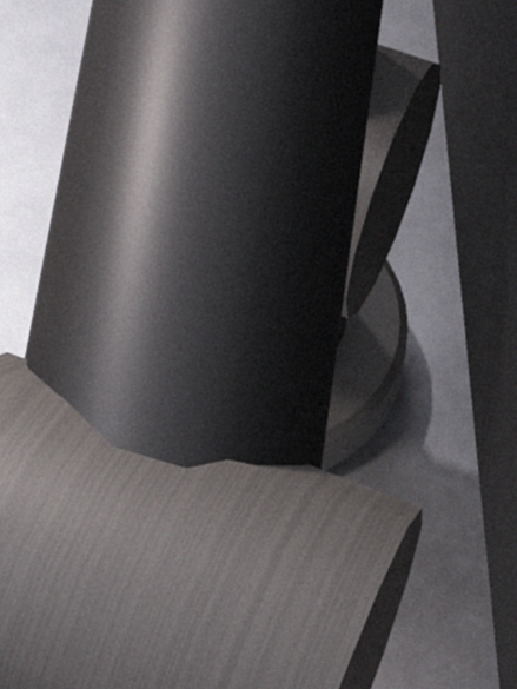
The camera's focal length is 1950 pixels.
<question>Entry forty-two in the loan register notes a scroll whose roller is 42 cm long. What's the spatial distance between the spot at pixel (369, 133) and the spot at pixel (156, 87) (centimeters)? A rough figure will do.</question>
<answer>22</answer>
